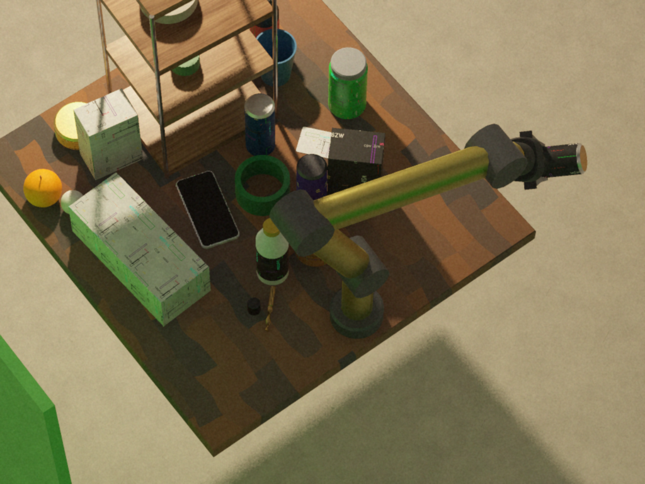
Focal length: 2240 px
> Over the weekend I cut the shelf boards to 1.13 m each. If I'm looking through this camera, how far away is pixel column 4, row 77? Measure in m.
5.1
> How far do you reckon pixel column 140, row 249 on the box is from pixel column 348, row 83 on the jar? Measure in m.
0.48
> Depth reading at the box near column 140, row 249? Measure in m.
3.8
